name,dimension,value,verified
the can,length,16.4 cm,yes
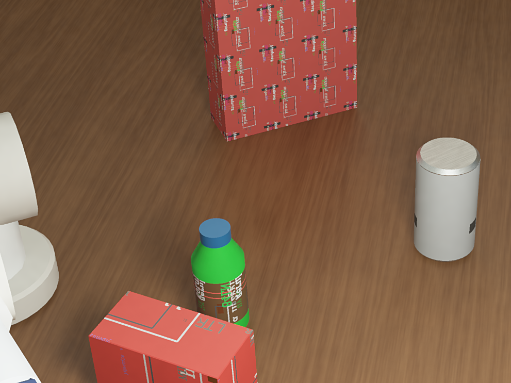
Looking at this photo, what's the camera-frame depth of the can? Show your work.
Actual span = 16.4 cm, as given
Opposite edges: (444, 261), (449, 138)
Apparent span = √((449 - 444)² + (261 - 138)²) = 123 px
Focal length ≈ 1140 px
Depth = focal length · actual span / apparent span = 1140 · 16.4 / 123 = 152.0 cm
